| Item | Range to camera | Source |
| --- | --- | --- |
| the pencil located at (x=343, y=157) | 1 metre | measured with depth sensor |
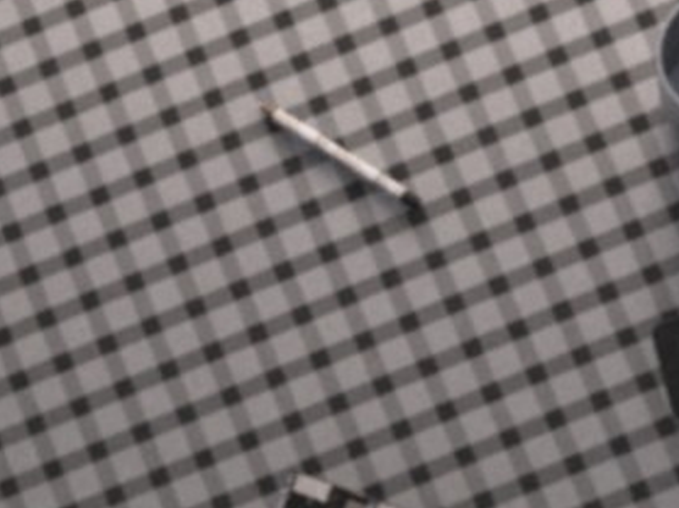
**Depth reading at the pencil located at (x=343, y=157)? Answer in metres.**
1 metre.

